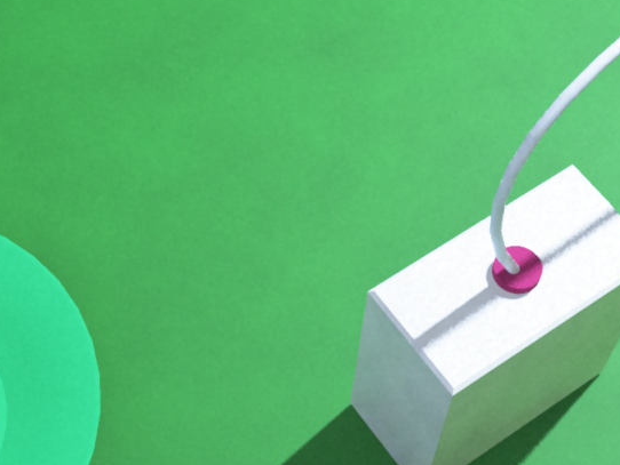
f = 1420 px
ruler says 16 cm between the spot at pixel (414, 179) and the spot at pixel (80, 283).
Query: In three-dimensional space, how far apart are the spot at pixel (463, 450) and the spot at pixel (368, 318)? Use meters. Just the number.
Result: 0.078
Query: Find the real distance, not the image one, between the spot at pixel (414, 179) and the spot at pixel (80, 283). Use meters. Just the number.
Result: 0.16
